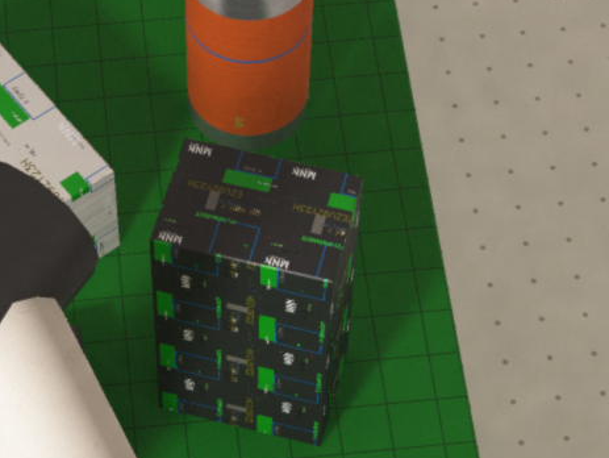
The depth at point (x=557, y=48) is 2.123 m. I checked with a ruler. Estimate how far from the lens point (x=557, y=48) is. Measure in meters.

2.123 m

